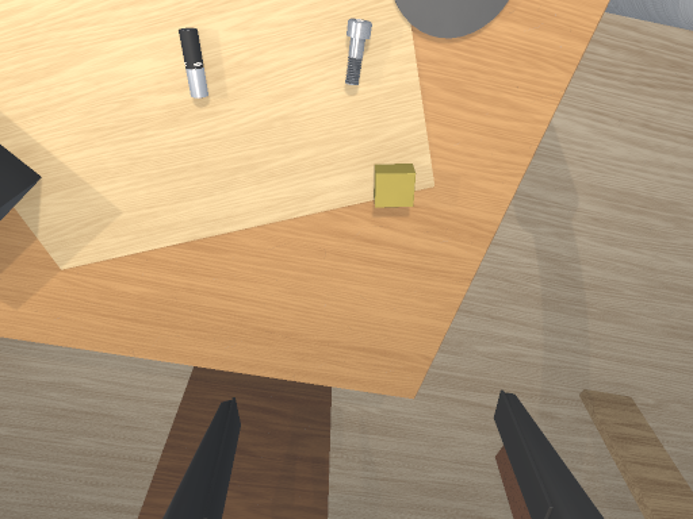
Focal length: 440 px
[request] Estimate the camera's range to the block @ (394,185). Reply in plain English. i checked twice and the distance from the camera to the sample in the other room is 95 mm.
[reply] Approximately 398 mm.
